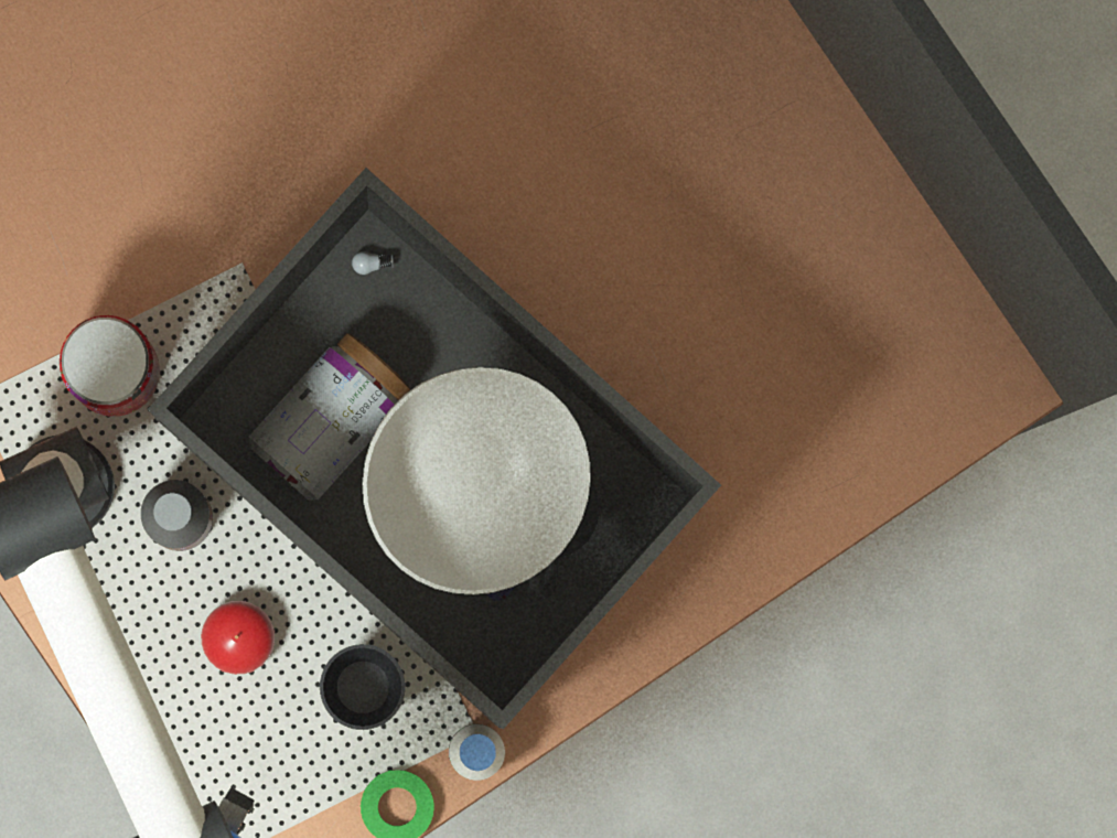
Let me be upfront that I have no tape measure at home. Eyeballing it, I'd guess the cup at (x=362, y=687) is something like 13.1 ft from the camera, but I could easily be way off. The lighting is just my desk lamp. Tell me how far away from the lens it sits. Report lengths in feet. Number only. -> 14.8
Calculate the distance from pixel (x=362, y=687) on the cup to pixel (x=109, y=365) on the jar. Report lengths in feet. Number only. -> 1.2
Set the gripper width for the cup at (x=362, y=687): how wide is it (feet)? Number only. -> 0.2
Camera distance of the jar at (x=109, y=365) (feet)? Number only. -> 14.3
